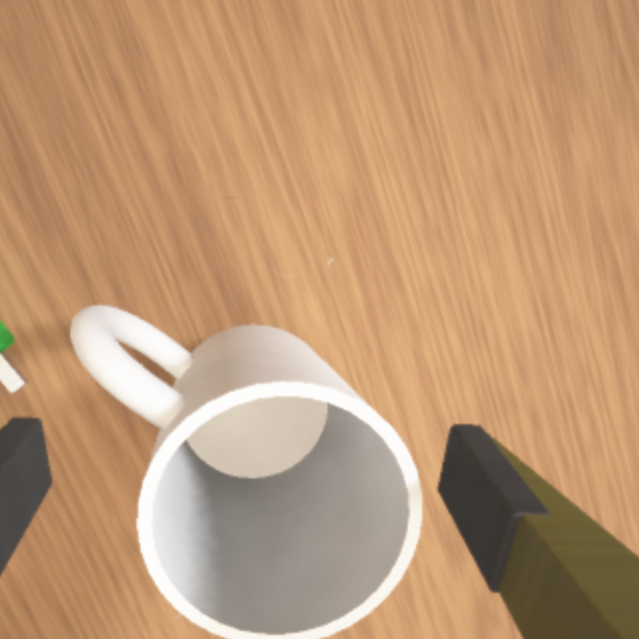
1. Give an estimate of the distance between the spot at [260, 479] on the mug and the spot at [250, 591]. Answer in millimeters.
69 mm
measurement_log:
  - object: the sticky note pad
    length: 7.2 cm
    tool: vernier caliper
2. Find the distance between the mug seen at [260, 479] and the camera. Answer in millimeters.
196 mm
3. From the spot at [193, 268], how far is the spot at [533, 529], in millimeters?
138 mm
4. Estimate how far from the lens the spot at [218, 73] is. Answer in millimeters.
178 mm
